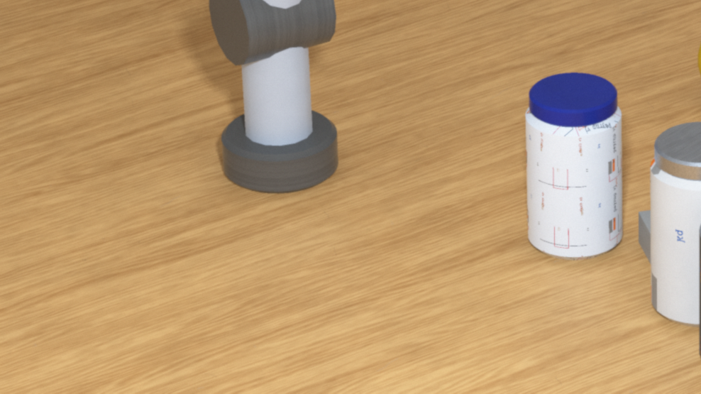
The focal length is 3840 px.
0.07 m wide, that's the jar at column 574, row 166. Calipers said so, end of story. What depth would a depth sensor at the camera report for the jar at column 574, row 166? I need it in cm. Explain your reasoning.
Real size = 7.0 cm (given)
Edges: (526, 166), (621, 165)
Size in the image = sqrt((621 - 526)^2 + (166 - 165)^2) = 95 px
Distance from the camera = focal length * real size / size in the image = 3840 * 7.0 / 95 = 282.9 cm
